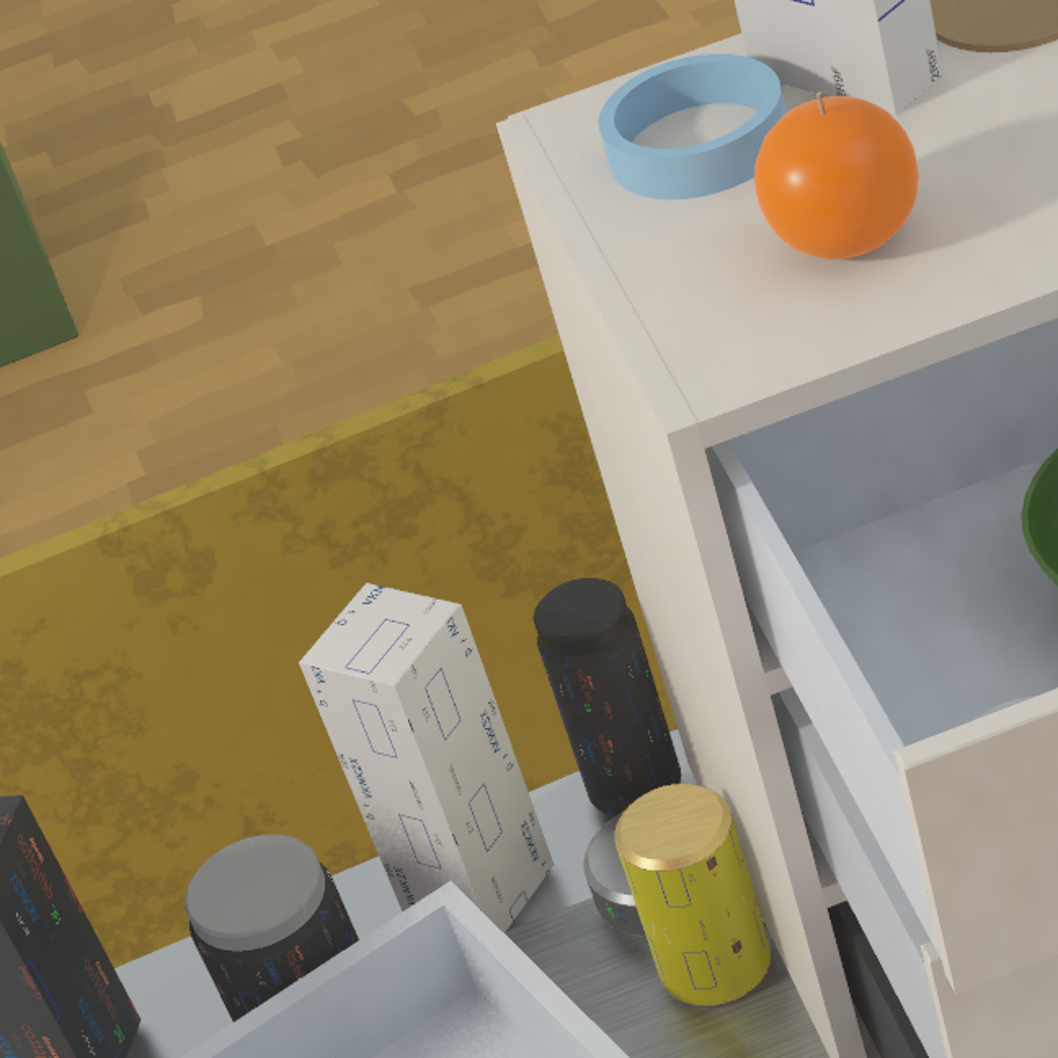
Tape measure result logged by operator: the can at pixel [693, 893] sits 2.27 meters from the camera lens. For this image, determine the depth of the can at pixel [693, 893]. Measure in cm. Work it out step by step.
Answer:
Distance from the camera = 227.0 cm (given)
No estimate is needed, so the answer is 227.0 cm.
